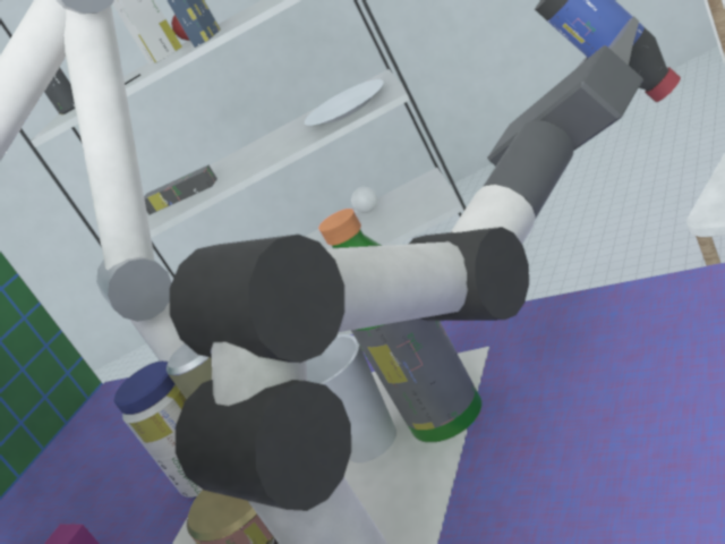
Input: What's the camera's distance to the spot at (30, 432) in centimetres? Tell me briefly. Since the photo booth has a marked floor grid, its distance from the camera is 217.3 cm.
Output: The answer is 217.3 cm.
